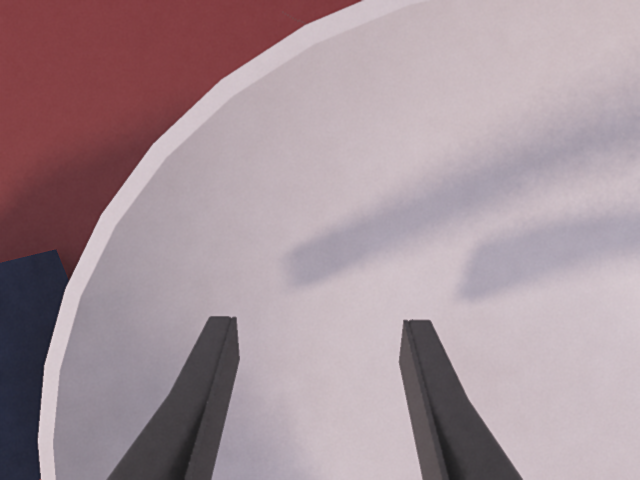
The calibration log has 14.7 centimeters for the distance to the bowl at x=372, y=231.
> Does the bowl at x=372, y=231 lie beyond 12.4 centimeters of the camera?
yes
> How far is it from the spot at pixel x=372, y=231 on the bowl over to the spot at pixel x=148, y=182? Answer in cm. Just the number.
6.7
